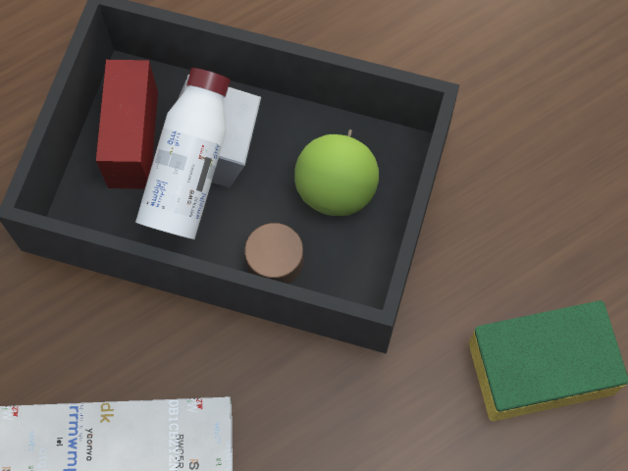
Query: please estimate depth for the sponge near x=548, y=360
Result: About 82.5 centimeters
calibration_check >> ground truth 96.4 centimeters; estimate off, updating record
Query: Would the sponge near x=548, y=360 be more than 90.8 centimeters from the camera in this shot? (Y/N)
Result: Y
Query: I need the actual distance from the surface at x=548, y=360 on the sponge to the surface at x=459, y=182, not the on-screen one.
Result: About 20.2 centimeters
